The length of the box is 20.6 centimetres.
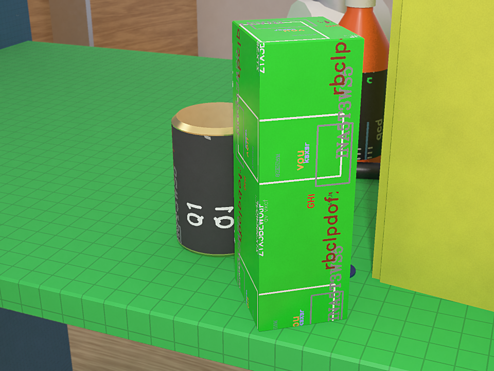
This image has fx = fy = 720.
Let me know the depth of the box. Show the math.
True span = 20.6 cm (from the question)
Endpoints: (297, 17), (301, 325)
Span in the image = √((301 − 297)² + (325 − 17)²) = 308 px
Distance = focal length × true span / span in the image = 720 × 20.6 / 308 = 48.2 cm
